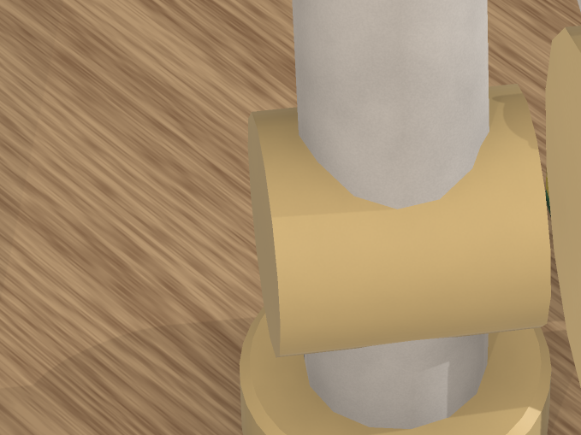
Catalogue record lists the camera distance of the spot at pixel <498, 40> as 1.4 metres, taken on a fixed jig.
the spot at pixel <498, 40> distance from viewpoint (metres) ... 1.4
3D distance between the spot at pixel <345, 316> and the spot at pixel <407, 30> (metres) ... 0.1
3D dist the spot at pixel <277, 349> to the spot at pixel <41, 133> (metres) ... 0.2
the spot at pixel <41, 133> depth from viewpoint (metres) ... 1.4
